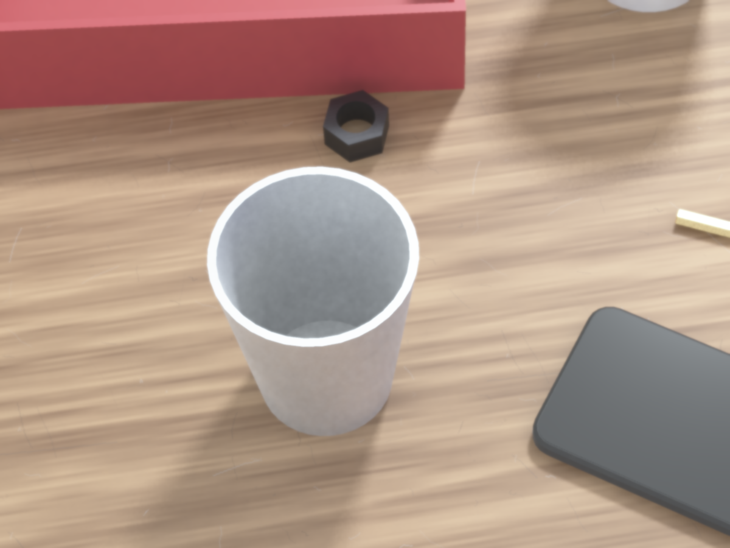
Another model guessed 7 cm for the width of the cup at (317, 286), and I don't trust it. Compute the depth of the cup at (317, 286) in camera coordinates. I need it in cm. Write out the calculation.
True size ≈ 7.2 cm
Edge pixels: (236, 338), (418, 253)
Size in pixels = √((418 − 236)² + (338 − 253)²) = 201 px
Focal length ≈ 1890 px
Depth = focal length × true size / size in pixels = 1890 × 7.2 / 201 = 67.7 cm
